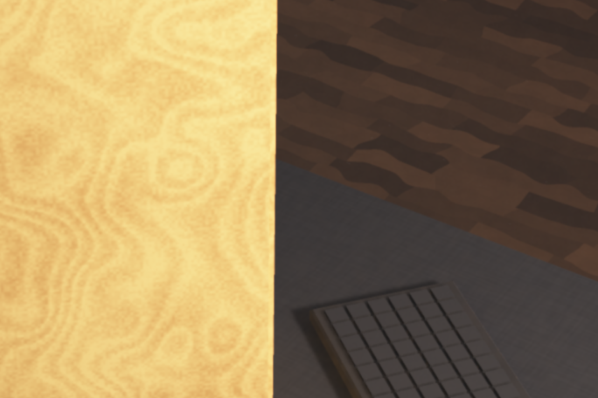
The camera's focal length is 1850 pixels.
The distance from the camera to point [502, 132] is 3.512 m.
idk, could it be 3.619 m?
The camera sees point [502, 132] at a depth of 3.512 m.
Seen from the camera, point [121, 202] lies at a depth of 1.061 m.
